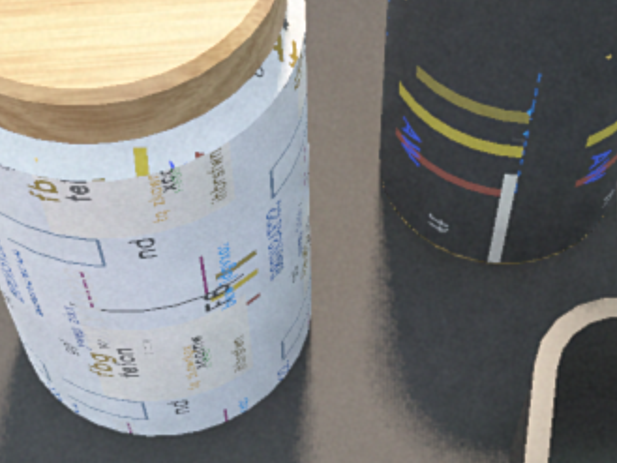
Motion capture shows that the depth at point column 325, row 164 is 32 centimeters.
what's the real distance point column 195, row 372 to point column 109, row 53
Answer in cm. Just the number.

8.3

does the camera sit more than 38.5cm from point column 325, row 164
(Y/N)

N

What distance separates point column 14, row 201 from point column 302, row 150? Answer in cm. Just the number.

5.1

